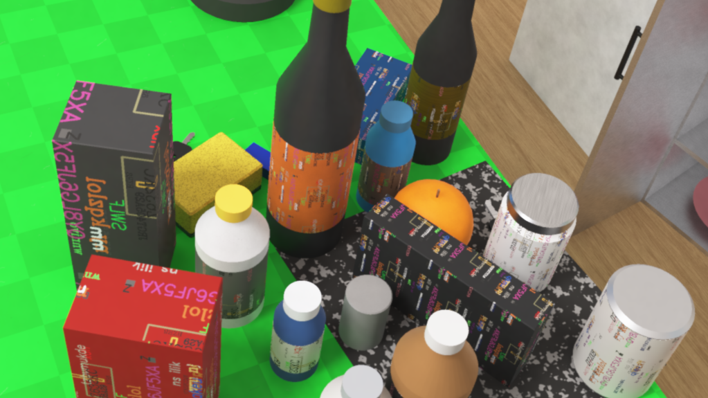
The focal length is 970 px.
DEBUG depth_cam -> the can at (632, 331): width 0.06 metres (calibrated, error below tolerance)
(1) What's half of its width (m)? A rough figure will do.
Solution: 0.03 metres
